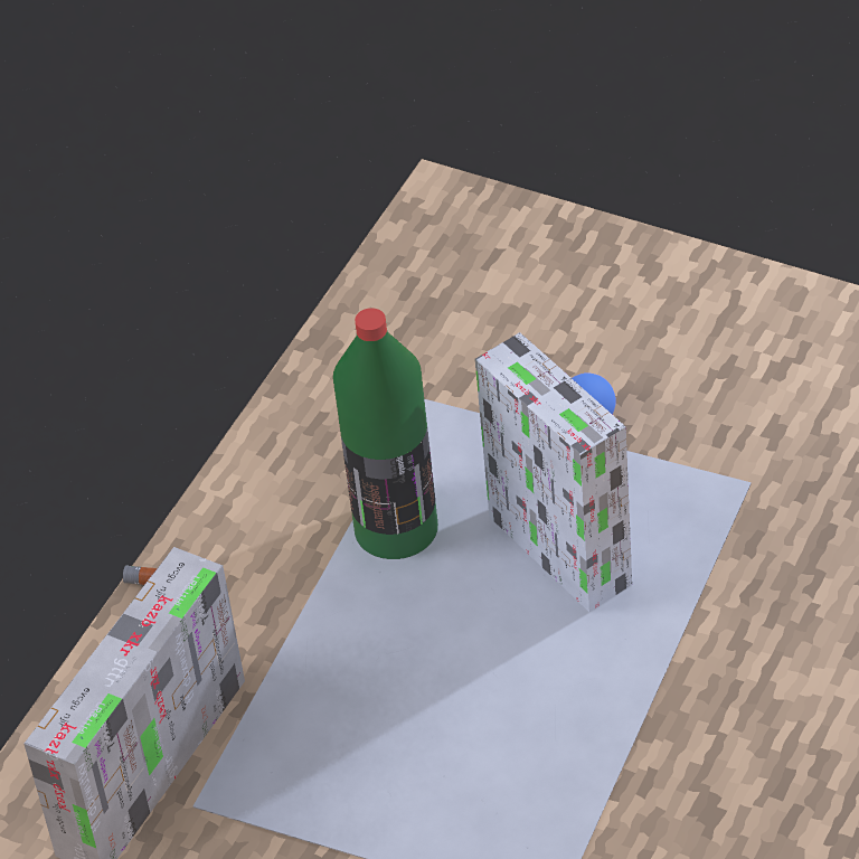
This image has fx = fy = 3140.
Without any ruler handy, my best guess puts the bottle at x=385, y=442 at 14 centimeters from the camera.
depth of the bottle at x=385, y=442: 312 centimeters
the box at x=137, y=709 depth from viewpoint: 295 centimeters
